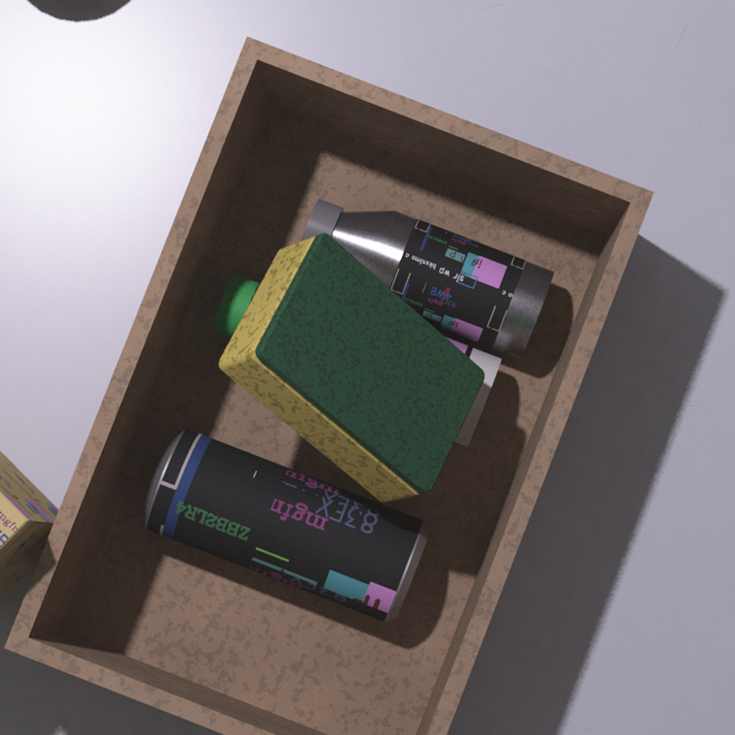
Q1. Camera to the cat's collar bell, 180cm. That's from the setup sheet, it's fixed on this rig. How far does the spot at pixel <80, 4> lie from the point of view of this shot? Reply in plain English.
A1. The spot at pixel <80, 4> has a depth from the camera of 126.6cm.

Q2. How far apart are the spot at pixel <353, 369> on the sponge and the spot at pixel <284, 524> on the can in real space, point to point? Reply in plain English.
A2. As the crow flies, the spot at pixel <353, 369> on the sponge to the spot at pixel <284, 524> on the can is 10.3cm.

